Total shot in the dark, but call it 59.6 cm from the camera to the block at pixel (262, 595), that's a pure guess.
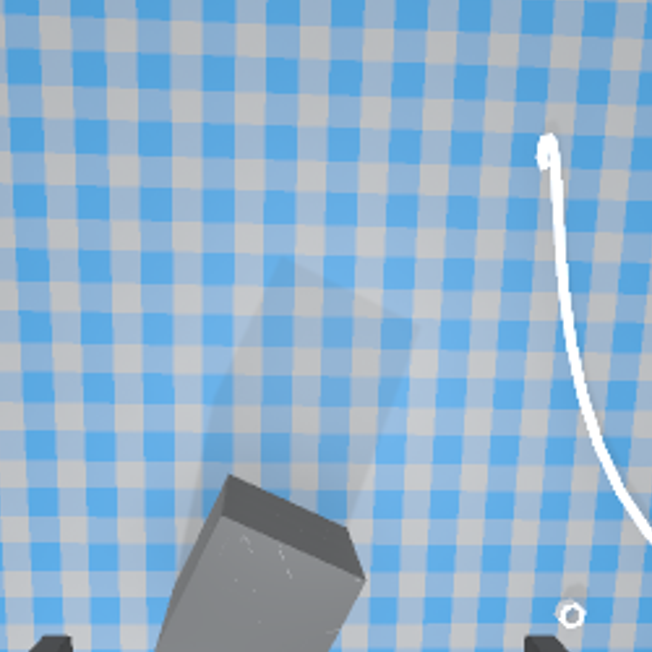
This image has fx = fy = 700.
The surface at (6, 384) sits 25.8 cm from the camera.
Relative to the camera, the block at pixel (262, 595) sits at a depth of 21.7 cm.
